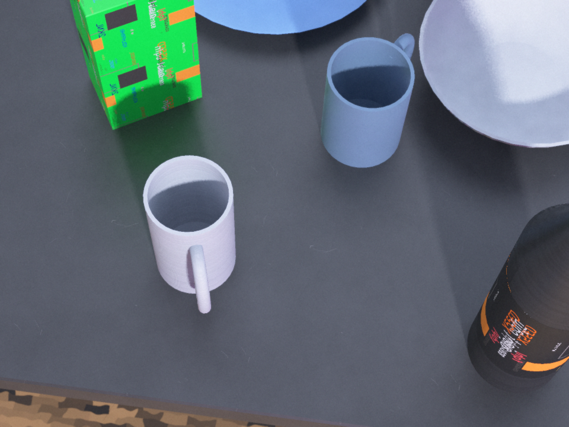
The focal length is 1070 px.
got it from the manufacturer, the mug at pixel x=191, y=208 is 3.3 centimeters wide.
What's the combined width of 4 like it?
It works out to 13.2 centimeters.

